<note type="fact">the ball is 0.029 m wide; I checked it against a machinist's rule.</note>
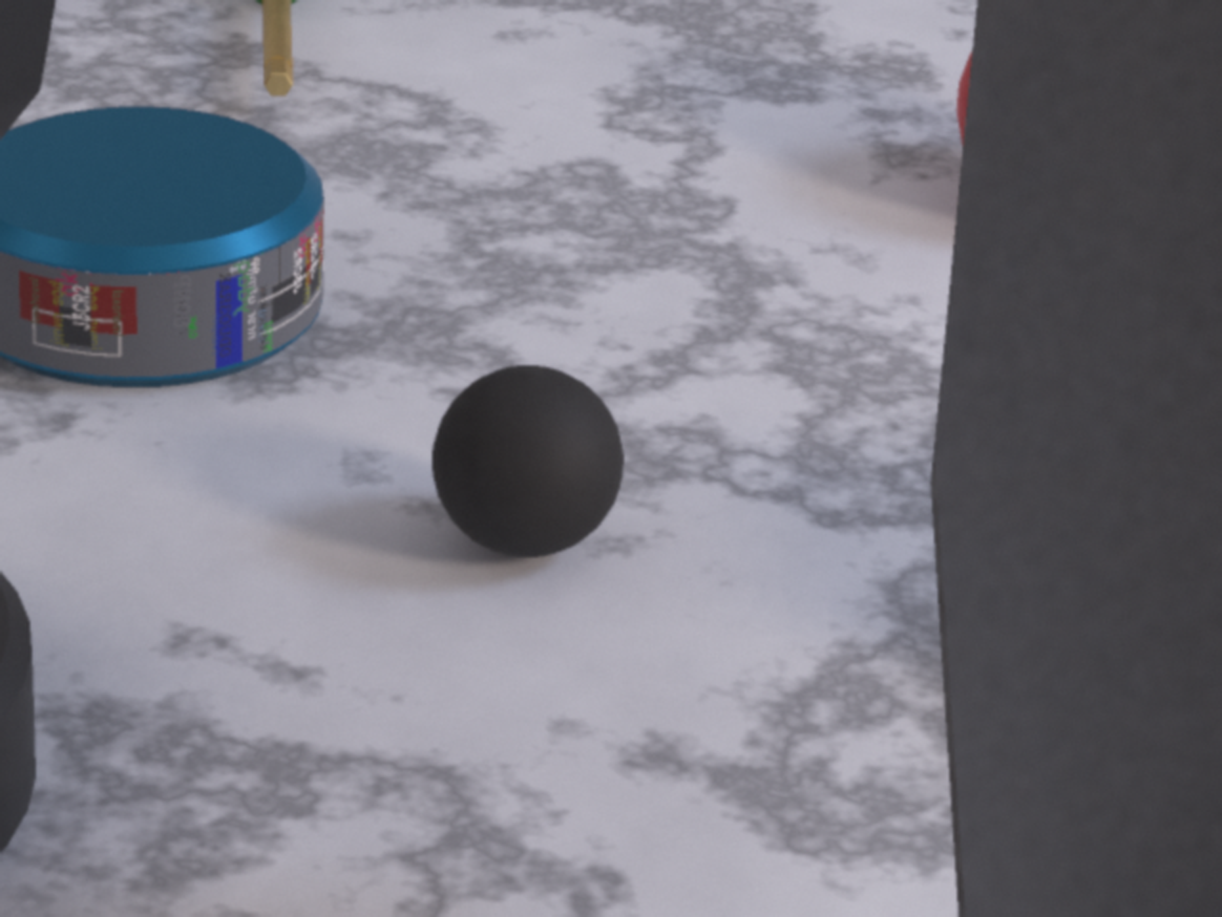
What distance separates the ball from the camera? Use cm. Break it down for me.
Real span = 2.9 cm (from the question)
Opposite edges: (432, 461), (623, 461)
Span in the image = 623 - 432 = 191 px
Focal length ~ 3850 px
Distance from the camera = focal length * real span / span in the image = 3850 * 2.9 / 191 = 58.5 cm
